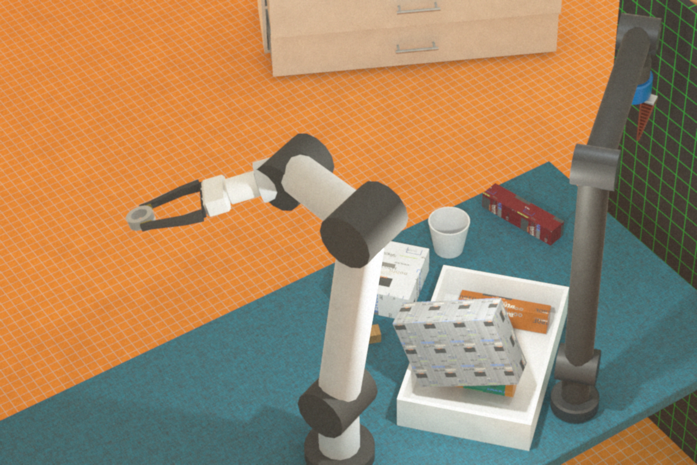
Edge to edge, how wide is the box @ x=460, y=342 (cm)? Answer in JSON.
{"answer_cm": 22}

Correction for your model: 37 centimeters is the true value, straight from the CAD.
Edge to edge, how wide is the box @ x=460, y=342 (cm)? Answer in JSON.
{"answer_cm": 37}

